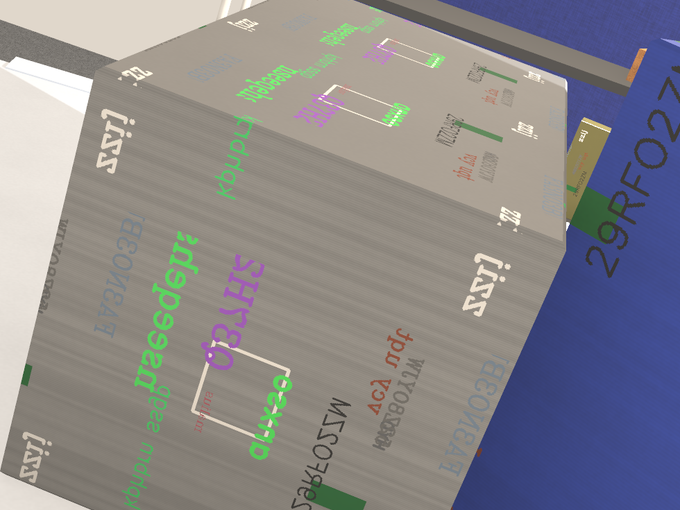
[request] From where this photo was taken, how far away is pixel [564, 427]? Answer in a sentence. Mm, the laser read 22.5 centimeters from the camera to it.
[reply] The depth is 22.5 centimeters.
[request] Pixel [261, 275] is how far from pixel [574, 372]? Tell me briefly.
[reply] 7.2 centimeters
